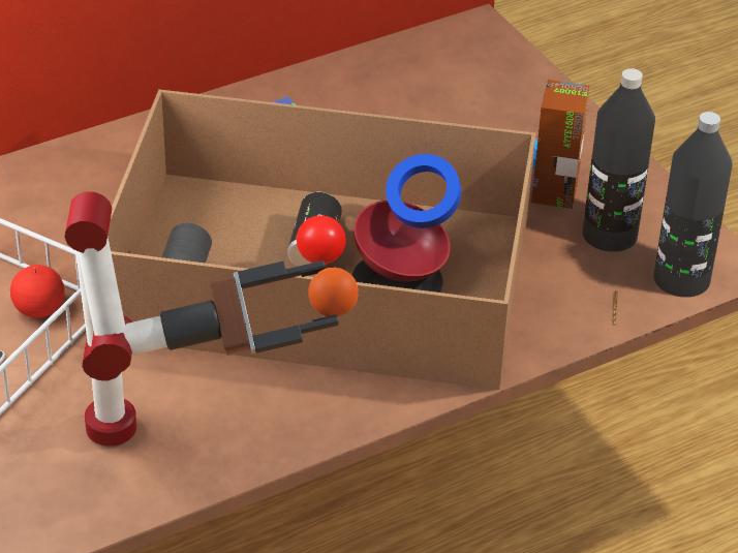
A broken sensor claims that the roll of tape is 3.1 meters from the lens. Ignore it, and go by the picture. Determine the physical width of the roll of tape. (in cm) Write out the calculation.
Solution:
Distance ~ 308.9 cm
Edge pixels: (390, 204), (457, 177)
Span in the image = sqrt((457 - 390)**2 + (204 - 177)**2) = 72 px
Focal length ~ 2010 px
Actual span = distance * span in the image / focal length = 308.9 * 72 / 2010 = 11.1 cm
